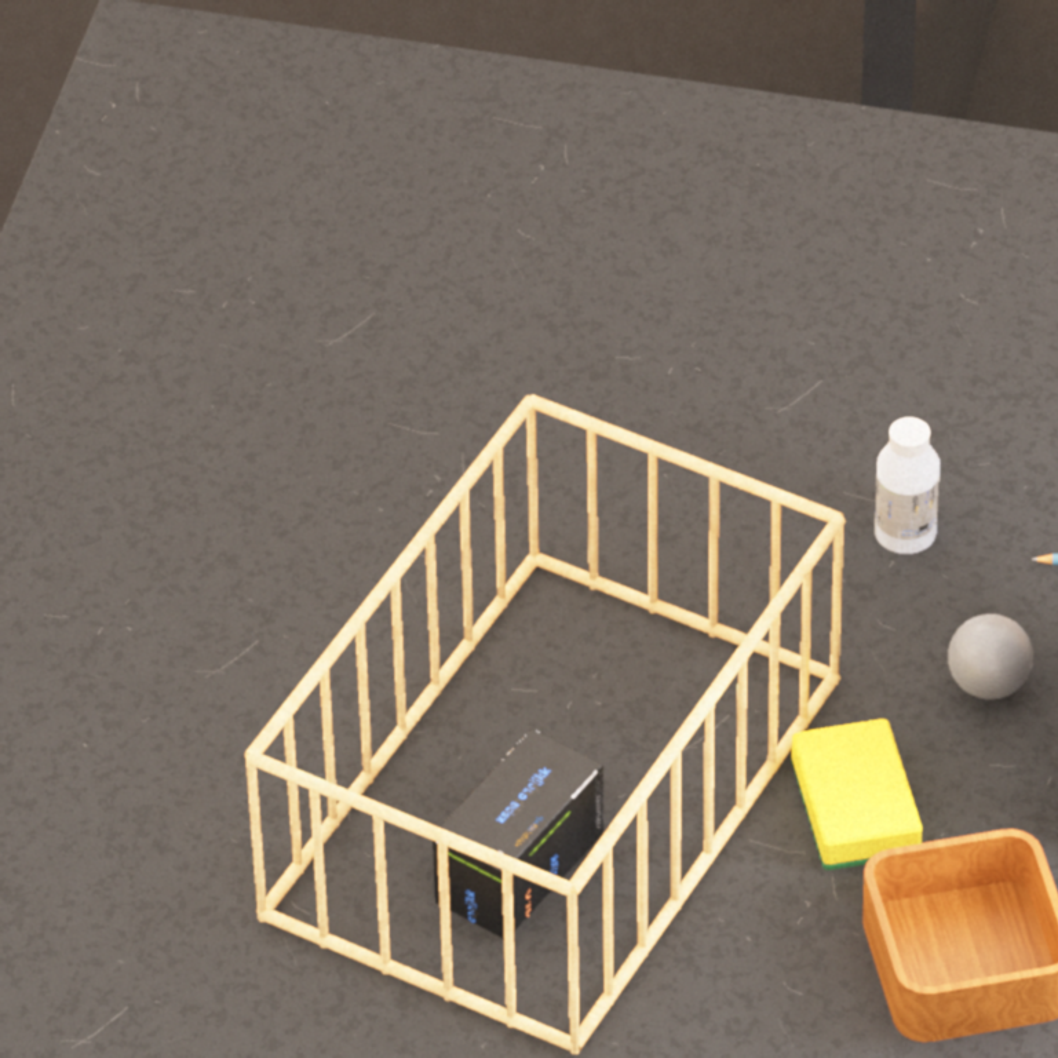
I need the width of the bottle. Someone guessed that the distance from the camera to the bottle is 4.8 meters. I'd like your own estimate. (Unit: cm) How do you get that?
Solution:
Distance: about 448.6 cm
Edges: (876, 484), (937, 486)
Apparent span = sqrt((937 - 876)^2 + (486 - 484)^2) = 61 px
Focal length: about 5890 px
True span = distance * apparent span / focal length = 448.6 * 61 / 5890 = 4.6 cm
